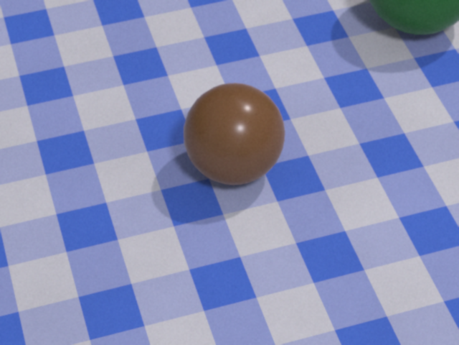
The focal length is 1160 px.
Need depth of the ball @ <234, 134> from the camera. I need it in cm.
43.5 centimeters
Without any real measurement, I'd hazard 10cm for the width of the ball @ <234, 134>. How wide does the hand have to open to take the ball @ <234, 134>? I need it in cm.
3.9 centimeters
